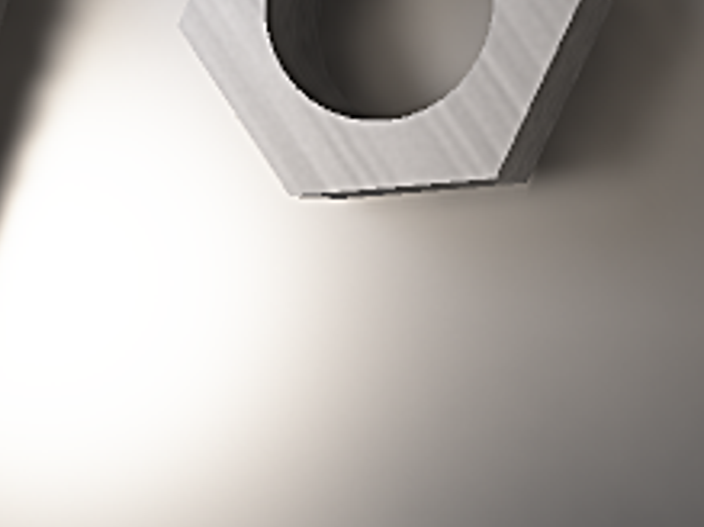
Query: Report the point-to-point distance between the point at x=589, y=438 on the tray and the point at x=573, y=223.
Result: 21 millimetres.
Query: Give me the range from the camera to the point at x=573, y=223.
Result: 159 millimetres.
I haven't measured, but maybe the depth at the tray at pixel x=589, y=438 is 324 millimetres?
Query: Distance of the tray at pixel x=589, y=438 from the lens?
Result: 159 millimetres.
